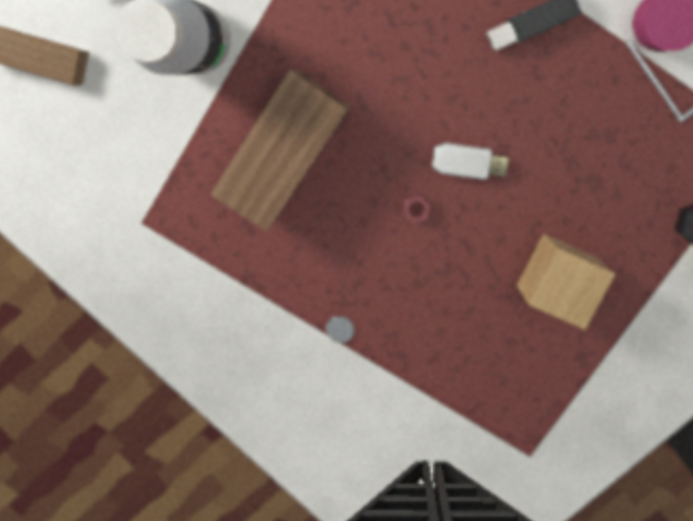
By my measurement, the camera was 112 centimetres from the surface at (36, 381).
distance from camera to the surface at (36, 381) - 112 centimetres
